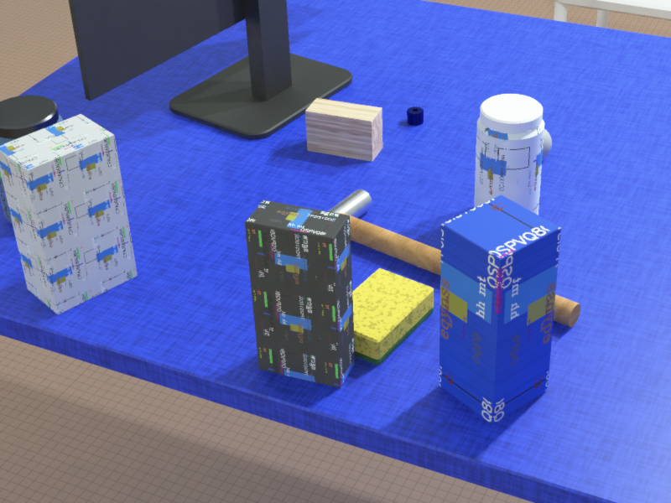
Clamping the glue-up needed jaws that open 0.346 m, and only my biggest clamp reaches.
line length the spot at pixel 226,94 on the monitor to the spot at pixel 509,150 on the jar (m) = 0.492
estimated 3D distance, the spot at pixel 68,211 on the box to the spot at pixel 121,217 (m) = 0.066
